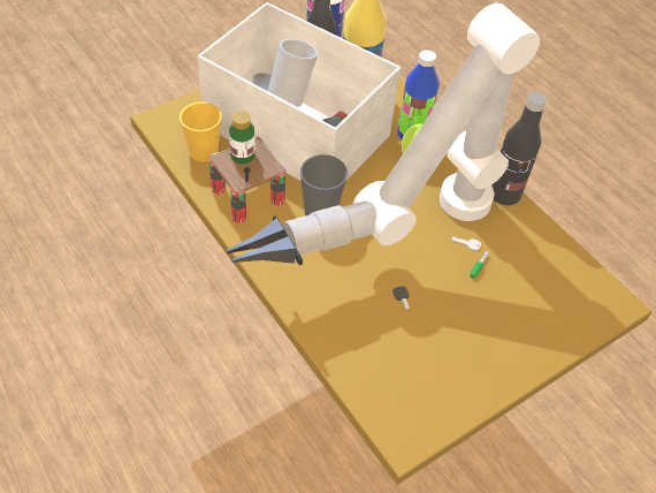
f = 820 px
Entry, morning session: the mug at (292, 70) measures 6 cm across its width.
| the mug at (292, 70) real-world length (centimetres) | 10 |
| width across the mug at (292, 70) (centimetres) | 6 |
